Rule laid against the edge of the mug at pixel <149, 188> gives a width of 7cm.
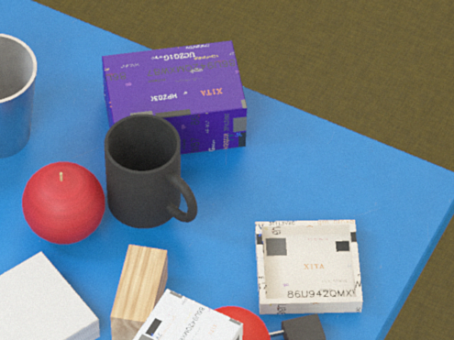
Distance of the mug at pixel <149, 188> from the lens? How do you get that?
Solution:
Real size = 7.0 cm (as stated)
Edge pixels: (105, 177), (179, 165)
Size in the image = √((179 - 105)² + (177 - 165)²) = 75 px
Focal length ≈ 1890 px
Depth = focal length × real size / size in the image = 1890 × 7.0 / 75 = 176.4 cm
